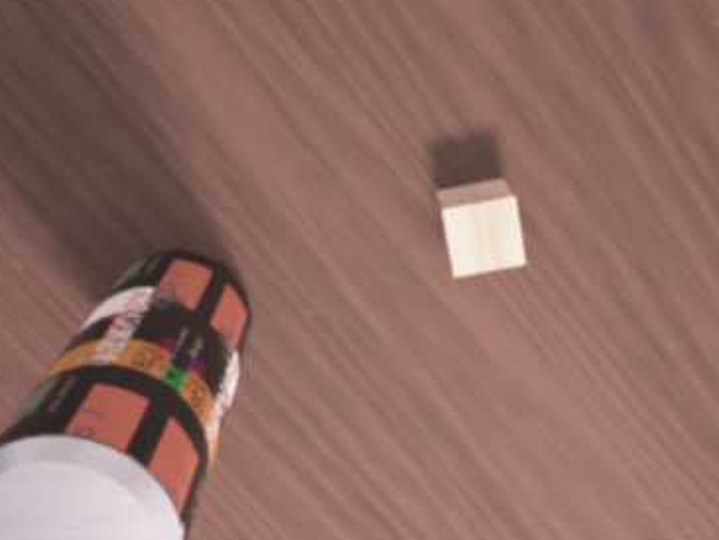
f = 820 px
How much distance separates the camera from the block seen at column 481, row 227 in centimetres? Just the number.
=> 27.5
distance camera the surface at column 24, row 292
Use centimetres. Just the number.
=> 31
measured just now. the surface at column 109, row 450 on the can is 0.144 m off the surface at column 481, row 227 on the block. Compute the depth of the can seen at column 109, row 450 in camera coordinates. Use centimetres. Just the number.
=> 18.2
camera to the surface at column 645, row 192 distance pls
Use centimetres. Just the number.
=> 29.5
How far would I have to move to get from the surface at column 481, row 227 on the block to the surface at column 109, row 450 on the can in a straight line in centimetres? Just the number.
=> 14.4
